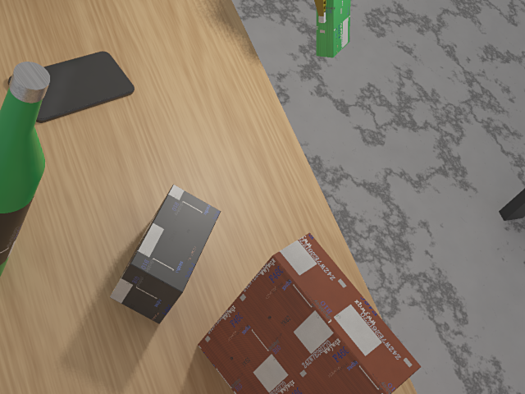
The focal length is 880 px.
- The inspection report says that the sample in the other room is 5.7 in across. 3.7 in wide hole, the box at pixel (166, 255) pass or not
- Yep
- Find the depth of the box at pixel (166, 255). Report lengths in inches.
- Its depth is about 37.6 in.
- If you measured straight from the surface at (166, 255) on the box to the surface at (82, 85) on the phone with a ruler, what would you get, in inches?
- Approximately 11.9 in.
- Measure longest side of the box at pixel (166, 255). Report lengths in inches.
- That's around 5.7 in.
